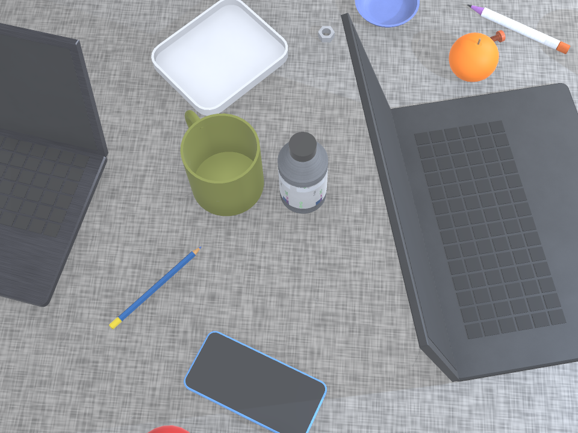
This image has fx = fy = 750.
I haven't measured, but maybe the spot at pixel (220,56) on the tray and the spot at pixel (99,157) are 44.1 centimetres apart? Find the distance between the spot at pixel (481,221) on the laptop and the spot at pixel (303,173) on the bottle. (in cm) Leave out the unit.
22.7
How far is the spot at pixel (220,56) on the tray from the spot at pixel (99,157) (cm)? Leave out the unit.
21.1
